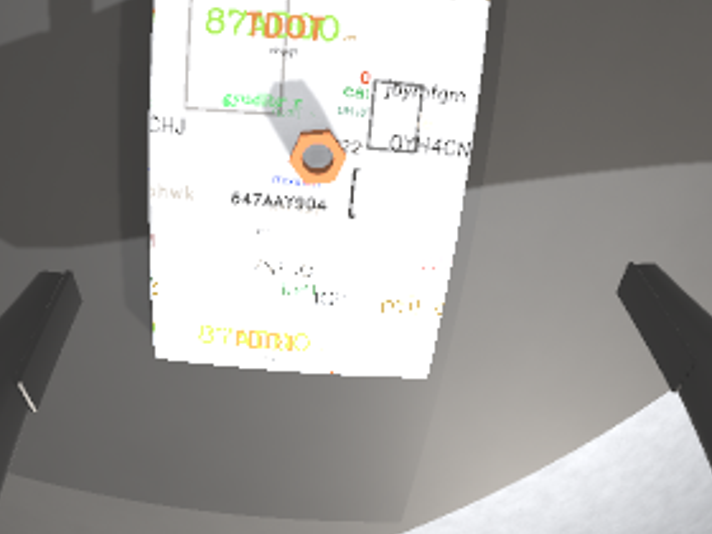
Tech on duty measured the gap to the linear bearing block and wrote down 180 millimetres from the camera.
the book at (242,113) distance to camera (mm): 203
